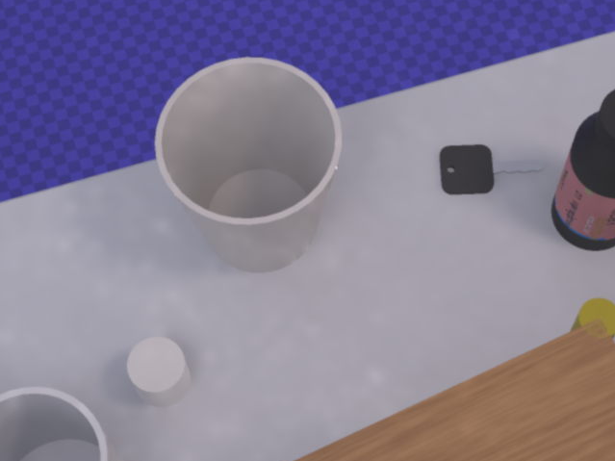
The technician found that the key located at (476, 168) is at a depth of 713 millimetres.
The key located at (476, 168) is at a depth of 713 millimetres.
